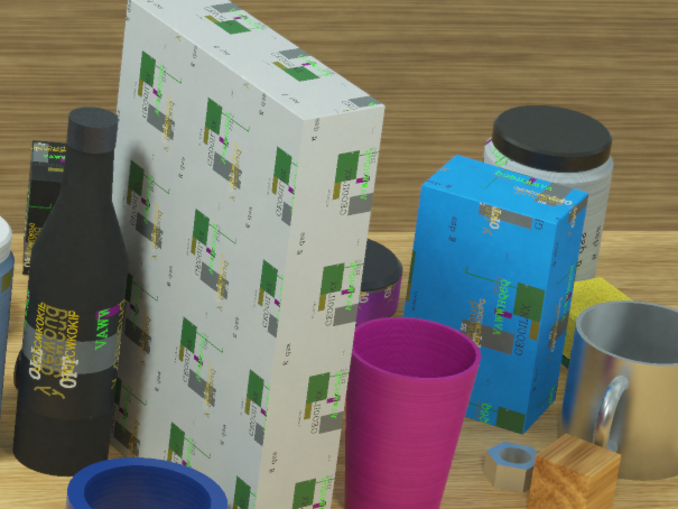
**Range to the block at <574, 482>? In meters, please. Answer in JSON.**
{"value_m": 2.4}

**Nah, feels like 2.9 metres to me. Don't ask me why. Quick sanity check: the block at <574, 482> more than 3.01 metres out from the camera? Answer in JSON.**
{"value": false}

